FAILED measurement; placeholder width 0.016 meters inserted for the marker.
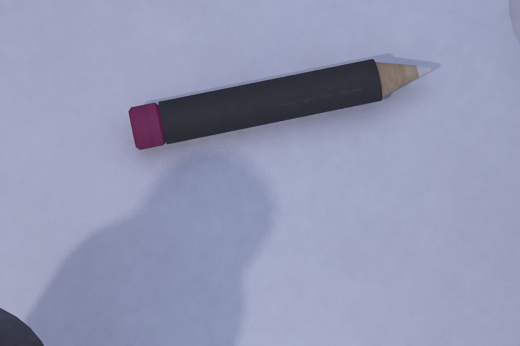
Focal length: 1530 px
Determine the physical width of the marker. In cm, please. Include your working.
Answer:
Depth ≈ 45.3 cm
Edge pixels: (277, 77), (285, 120)
Apparent size = sqrt((285 - 277)^2 + (120 - 77)^2) = 44 px
Real size = depth * apparent size / focal length = 45.3 * 44 / 1530 = 1.3 cm
